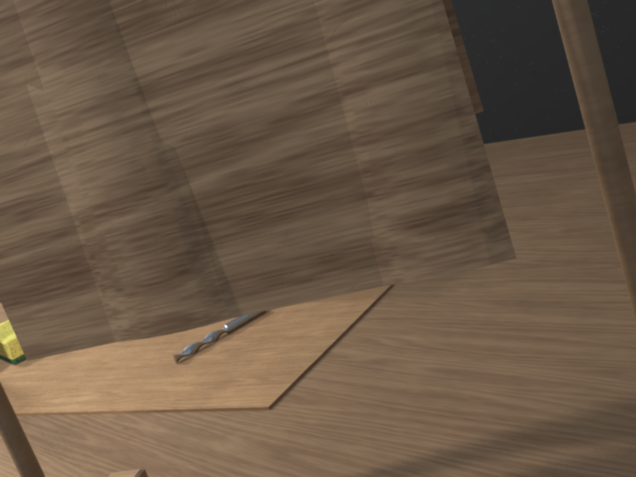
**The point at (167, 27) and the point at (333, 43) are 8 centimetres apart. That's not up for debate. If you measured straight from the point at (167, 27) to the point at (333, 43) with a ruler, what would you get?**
The answer is 8 centimetres.

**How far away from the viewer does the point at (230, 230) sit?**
40.5 centimetres from the camera.

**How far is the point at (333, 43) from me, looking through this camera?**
The camera is 36 centimetres from the point at (333, 43).

